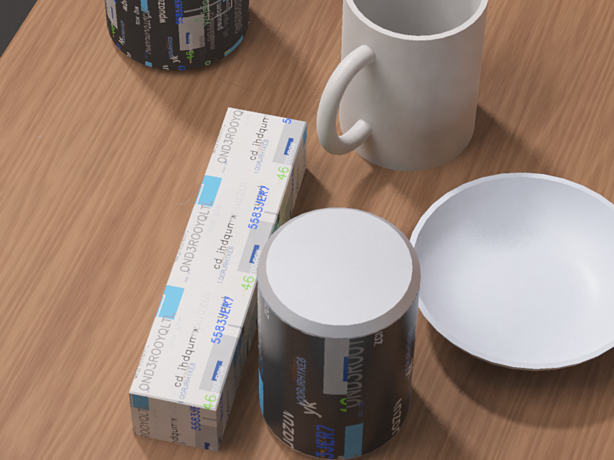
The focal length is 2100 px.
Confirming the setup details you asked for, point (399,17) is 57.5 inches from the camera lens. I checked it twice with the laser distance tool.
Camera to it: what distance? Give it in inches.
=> 57.5
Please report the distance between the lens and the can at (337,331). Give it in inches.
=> 47
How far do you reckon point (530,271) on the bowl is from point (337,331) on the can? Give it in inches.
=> 9.4
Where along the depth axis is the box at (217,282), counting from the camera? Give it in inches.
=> 52.3
